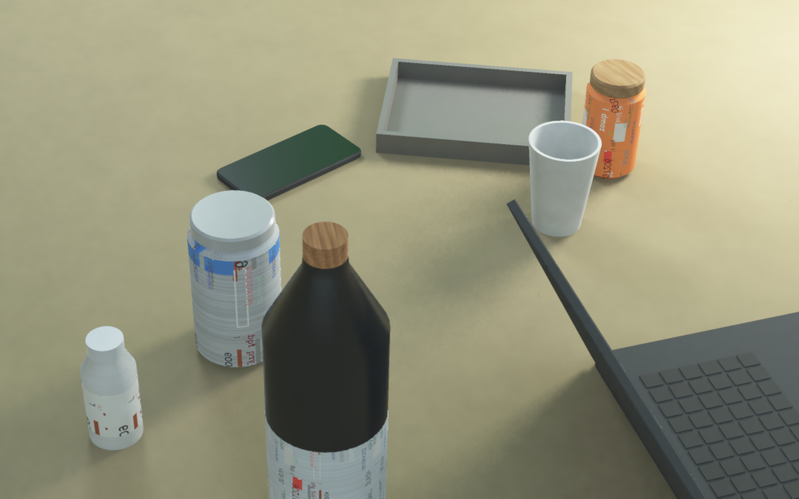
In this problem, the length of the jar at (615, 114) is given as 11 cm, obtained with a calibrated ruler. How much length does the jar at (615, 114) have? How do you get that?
Physical span ≈ 11.0 cm, as given
No estimate is needed, so the answer is 11.0 cm.
